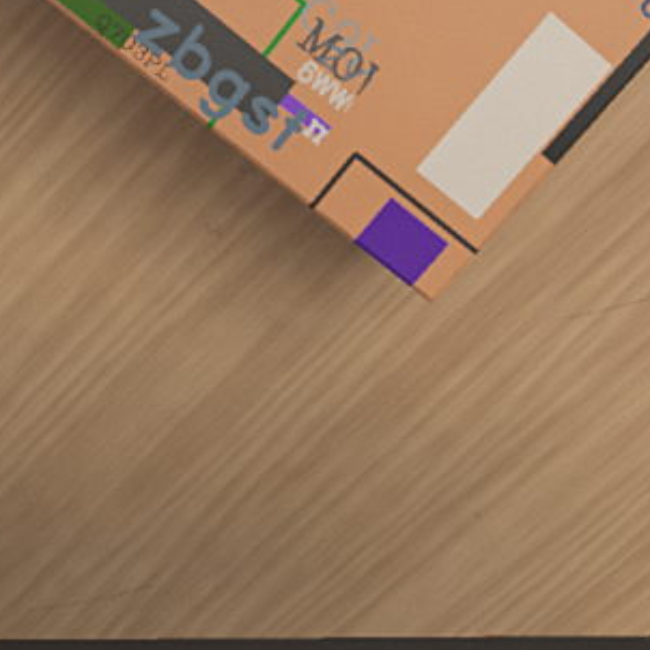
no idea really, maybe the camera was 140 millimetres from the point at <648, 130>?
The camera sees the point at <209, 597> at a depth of 212 millimetres.
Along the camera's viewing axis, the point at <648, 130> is 174 millimetres out.
